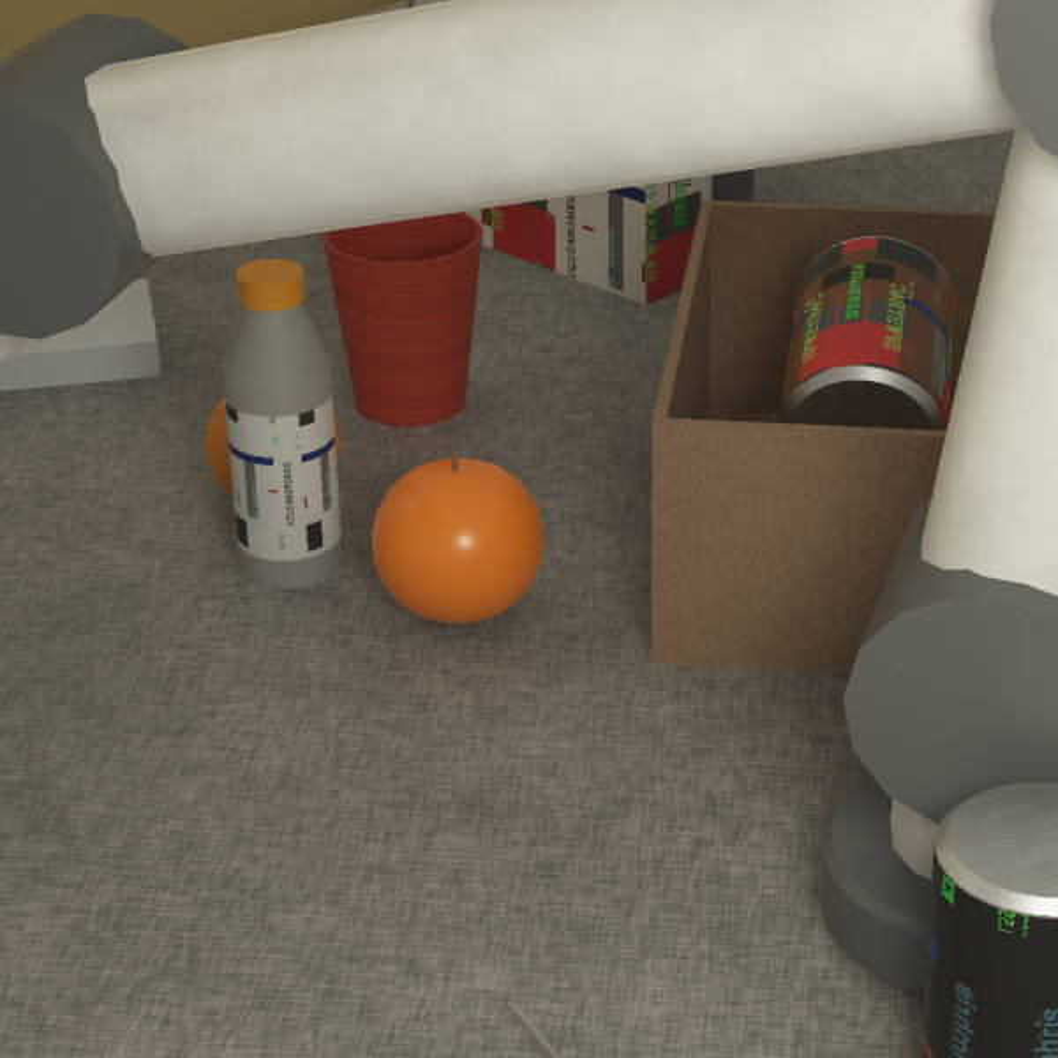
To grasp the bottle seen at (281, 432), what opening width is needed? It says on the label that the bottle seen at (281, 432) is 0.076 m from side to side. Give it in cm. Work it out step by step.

True span ~ 7.6 cm (your figure)
No estimate is needed, so the answer is 7.6 cm.
